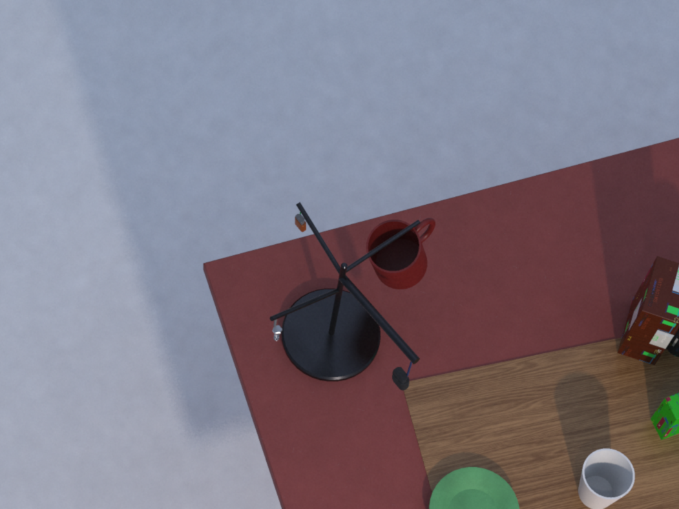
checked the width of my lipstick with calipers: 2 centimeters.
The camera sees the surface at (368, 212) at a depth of 390 centimeters.
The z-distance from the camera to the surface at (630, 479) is 264 centimeters.
